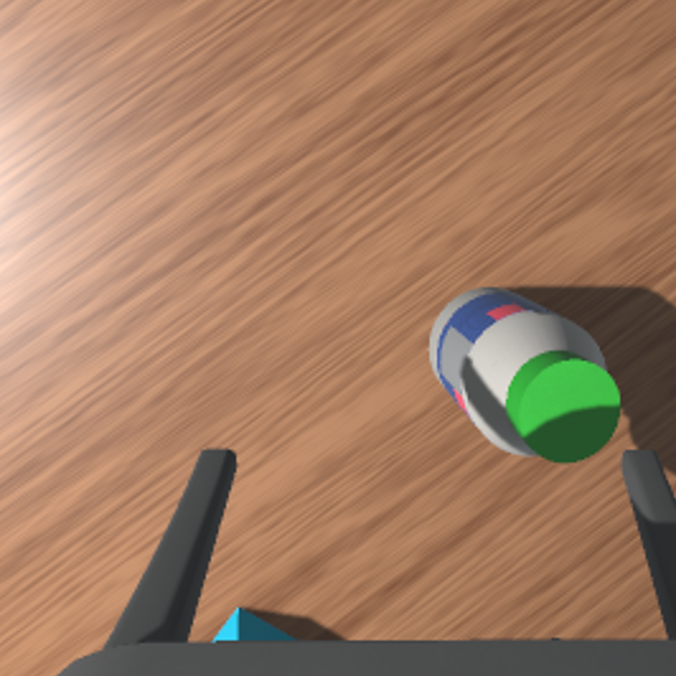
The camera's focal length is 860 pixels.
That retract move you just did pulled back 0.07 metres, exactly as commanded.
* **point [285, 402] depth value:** 0.32 metres
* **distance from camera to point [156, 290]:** 0.31 metres
